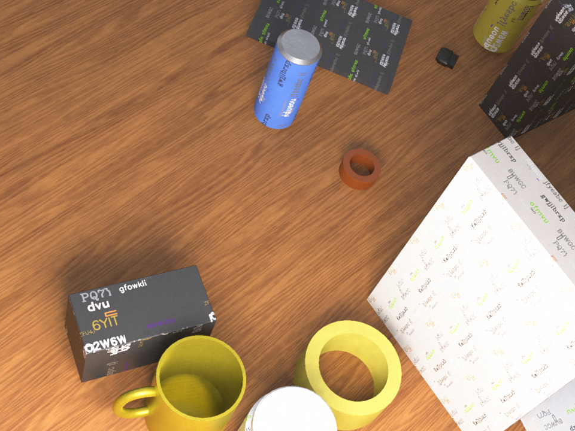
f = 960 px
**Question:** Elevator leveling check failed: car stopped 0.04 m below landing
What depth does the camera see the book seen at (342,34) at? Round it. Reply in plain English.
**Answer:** Close to 1.29 m.

